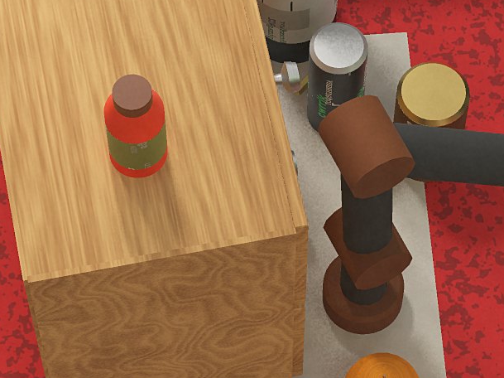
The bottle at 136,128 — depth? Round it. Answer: 178 centimeters.
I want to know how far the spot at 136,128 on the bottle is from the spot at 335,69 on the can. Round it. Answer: 38 centimeters.
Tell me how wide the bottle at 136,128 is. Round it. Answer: 4 centimeters.
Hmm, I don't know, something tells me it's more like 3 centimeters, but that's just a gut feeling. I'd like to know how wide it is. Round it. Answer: 4 centimeters.
